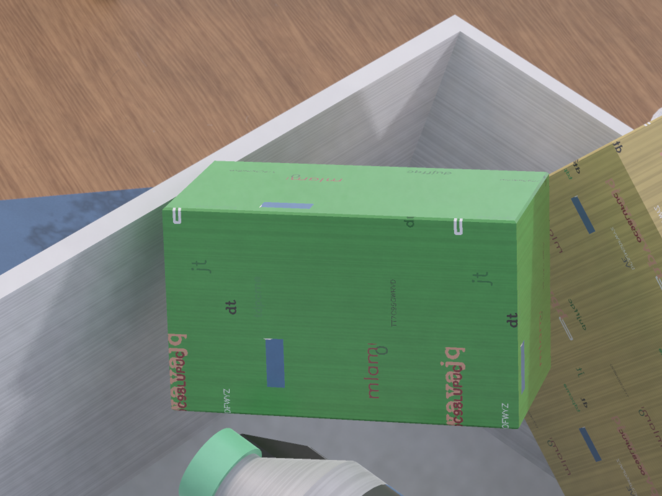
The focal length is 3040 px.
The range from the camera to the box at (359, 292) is 106.3 cm.
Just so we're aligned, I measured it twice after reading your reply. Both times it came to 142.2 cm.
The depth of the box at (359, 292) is 142.2 cm.
